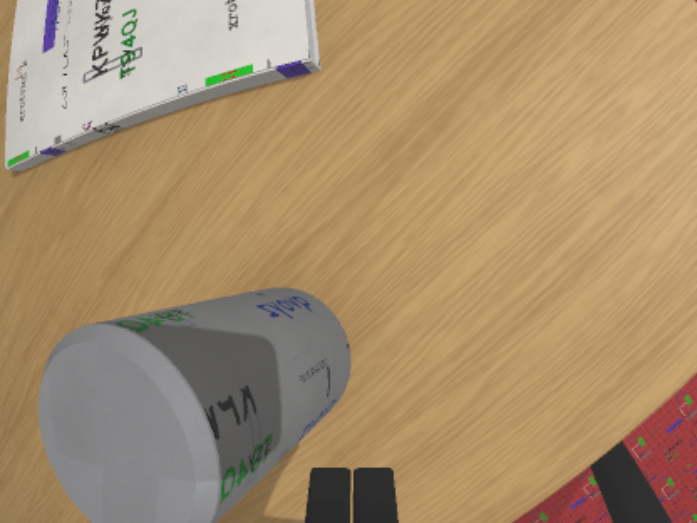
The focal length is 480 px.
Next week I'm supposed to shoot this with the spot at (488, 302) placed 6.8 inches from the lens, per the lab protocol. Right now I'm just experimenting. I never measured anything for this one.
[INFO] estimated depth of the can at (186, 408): 3.9 inches
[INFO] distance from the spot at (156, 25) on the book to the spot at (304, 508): 10.6 inches
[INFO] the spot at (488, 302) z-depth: 7.8 inches
